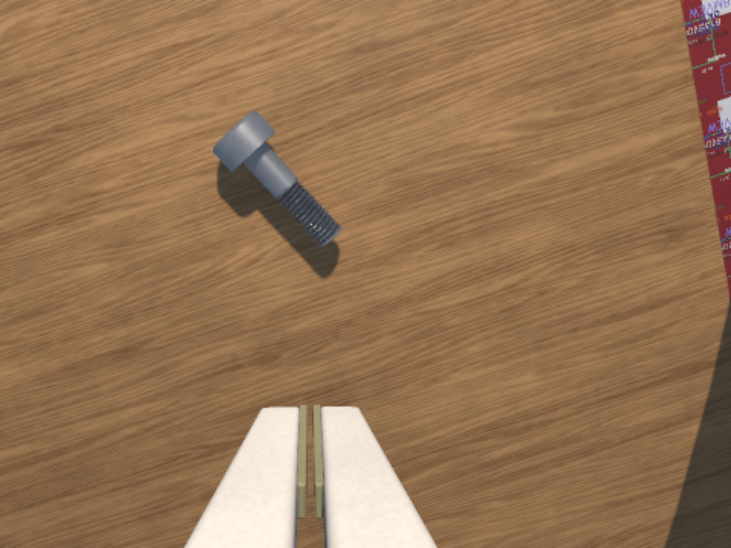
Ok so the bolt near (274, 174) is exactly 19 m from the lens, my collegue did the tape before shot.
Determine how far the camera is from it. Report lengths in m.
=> That 19 m doesn't fit this picture. I'd estimate 0.38 m.
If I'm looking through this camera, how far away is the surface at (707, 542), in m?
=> 0.519 m
